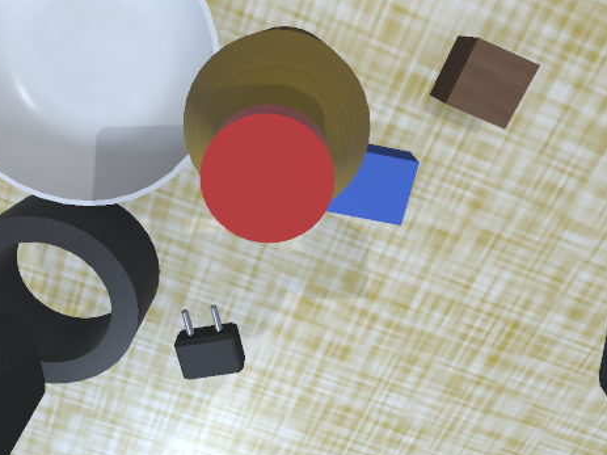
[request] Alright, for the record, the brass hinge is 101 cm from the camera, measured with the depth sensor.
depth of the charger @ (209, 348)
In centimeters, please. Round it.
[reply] About 33 cm
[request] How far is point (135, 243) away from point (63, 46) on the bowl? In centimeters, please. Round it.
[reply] About 12 cm
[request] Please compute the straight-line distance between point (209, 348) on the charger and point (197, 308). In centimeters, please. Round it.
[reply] About 3 cm
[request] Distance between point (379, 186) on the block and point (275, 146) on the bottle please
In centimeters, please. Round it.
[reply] About 18 cm
